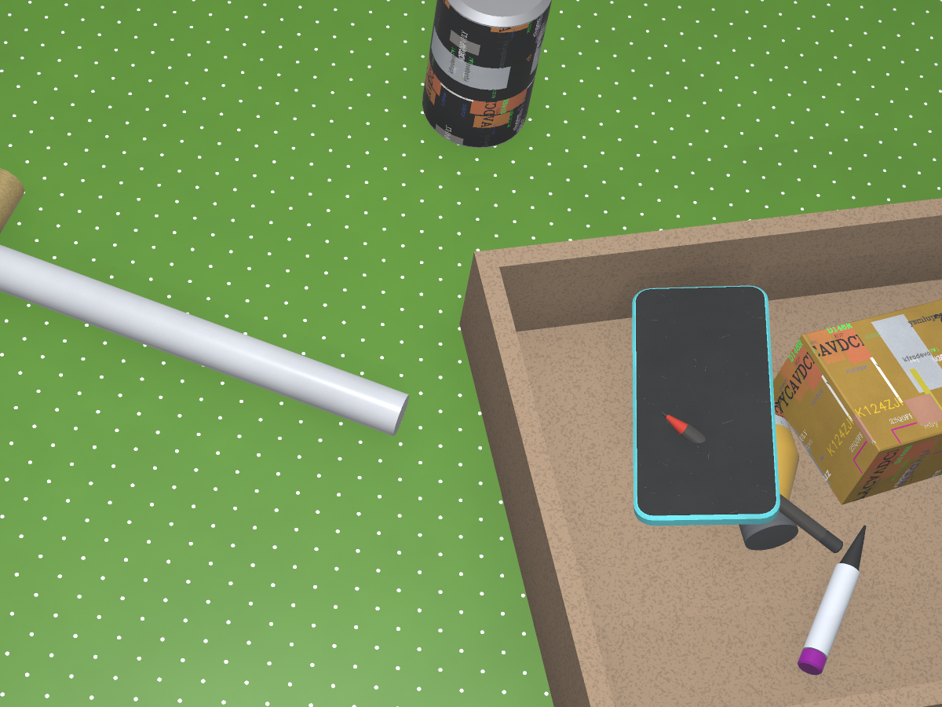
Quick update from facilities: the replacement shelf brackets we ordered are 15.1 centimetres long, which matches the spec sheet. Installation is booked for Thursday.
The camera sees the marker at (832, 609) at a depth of 111.8 centimetres.
